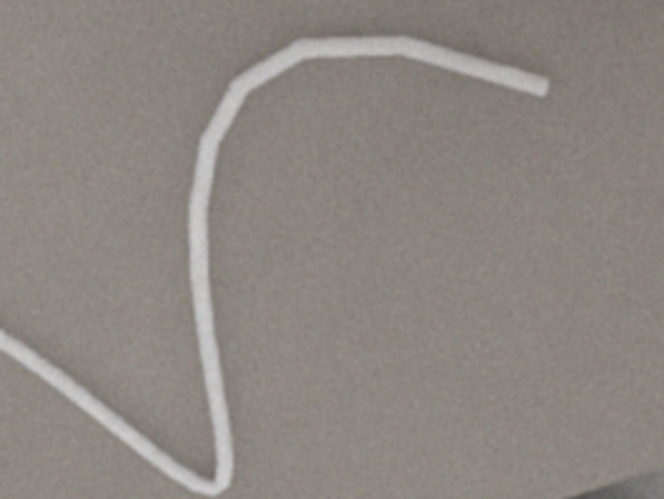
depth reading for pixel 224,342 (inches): 16.8
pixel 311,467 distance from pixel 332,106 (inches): 5.1
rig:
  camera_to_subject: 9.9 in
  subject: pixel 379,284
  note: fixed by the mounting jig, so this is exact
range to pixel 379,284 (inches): 9.9
